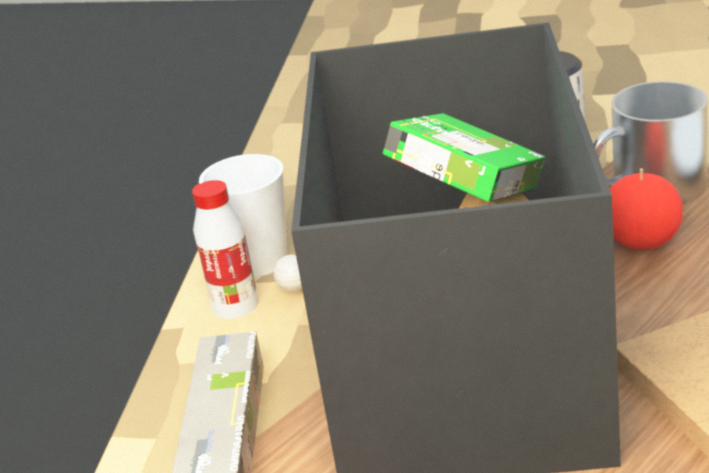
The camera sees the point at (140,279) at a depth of 246.5 cm.
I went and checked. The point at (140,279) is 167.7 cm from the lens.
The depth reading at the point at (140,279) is 167.7 cm.
